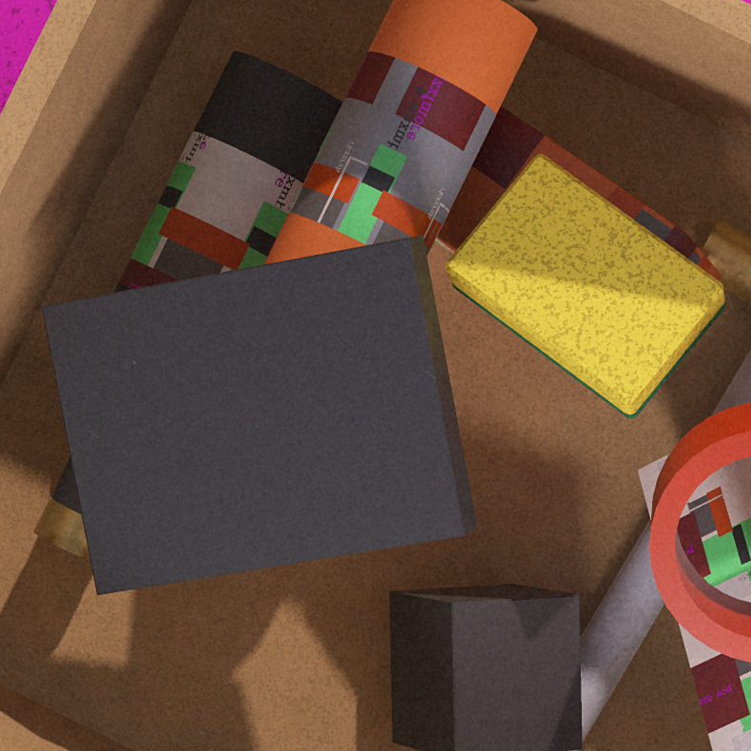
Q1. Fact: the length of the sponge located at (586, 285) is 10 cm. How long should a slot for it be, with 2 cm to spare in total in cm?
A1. That would be 12 cm.

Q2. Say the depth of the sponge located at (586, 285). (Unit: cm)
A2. Depth: 112 cm.

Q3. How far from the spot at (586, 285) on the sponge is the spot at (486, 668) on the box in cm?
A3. It comes to 17 cm.

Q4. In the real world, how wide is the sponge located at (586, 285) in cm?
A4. 7 cm wide.

